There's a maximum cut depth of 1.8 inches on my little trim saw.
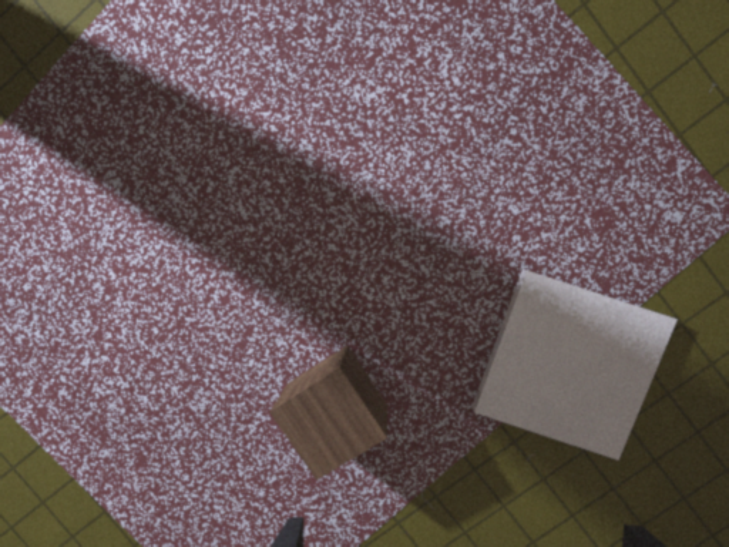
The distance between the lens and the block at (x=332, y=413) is 7.4 inches.
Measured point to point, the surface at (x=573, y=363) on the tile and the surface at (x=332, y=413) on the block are 4.3 inches apart.
